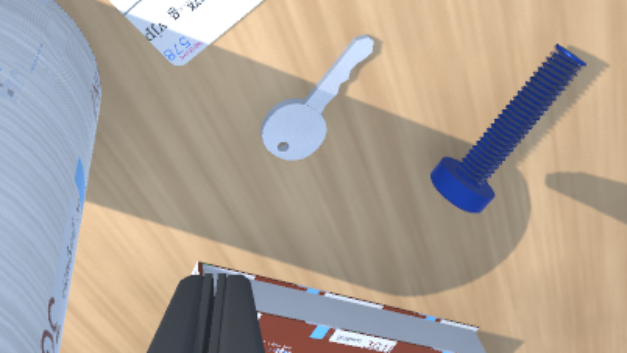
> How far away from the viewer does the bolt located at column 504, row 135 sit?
8in.
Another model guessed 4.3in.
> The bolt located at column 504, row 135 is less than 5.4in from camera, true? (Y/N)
N.
